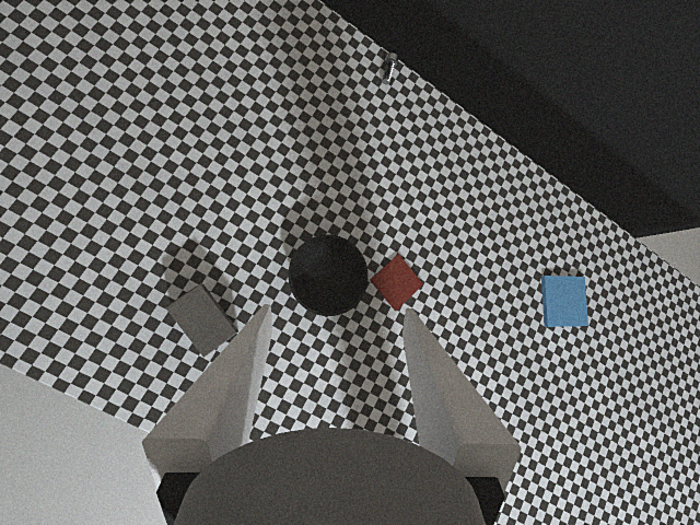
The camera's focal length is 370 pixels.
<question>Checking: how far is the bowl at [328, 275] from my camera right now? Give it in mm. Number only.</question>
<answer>408</answer>
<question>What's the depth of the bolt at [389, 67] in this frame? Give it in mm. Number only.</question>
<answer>447</answer>
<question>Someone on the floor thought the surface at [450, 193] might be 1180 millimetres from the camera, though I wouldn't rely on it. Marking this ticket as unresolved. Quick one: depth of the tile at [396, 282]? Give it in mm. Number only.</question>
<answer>428</answer>
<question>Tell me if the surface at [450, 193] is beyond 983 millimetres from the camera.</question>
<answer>no</answer>
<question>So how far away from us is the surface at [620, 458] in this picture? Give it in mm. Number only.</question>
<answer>492</answer>
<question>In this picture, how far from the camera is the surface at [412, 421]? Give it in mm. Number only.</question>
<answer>420</answer>
